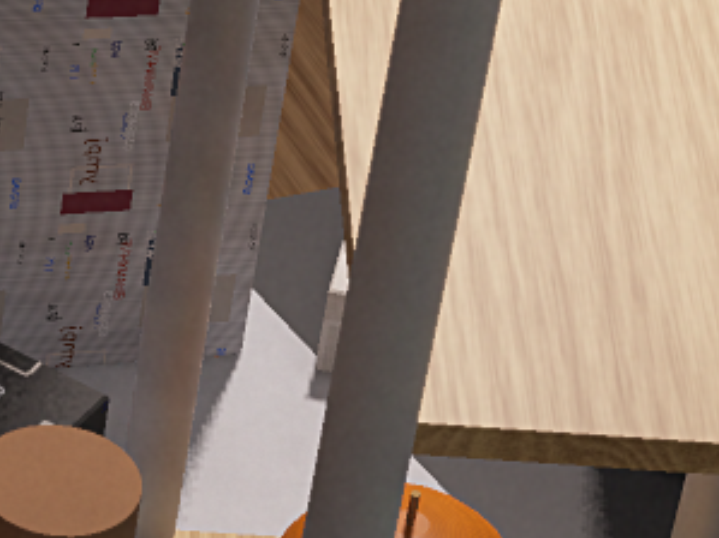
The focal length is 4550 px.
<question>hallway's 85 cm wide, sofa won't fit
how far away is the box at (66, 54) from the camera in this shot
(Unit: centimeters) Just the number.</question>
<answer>123.2</answer>
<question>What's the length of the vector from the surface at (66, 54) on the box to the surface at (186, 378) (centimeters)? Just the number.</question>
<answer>9.8</answer>
